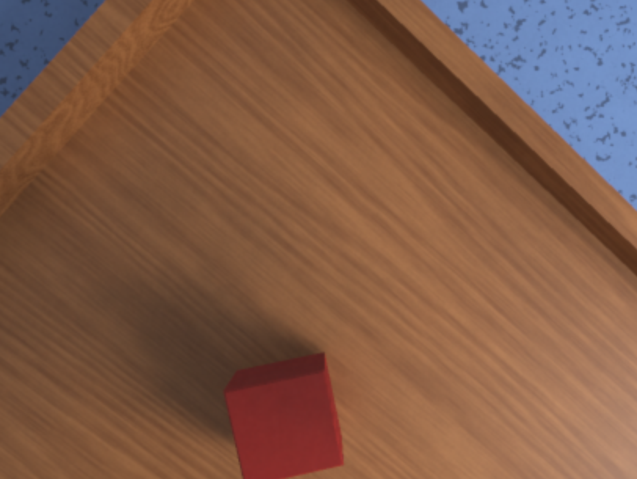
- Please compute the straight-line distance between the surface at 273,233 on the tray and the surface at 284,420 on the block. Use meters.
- 0.054 metres
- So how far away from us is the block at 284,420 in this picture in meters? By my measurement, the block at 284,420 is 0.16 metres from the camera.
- 0.16 metres
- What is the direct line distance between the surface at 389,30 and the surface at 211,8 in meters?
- 0.049 metres
